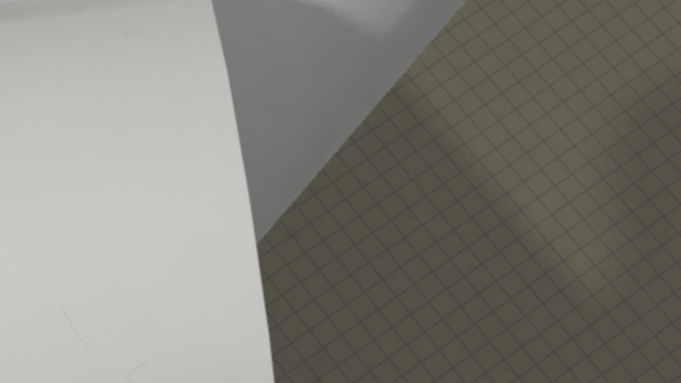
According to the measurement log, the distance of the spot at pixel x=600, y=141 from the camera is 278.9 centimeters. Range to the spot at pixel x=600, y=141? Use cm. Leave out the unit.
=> 278.9
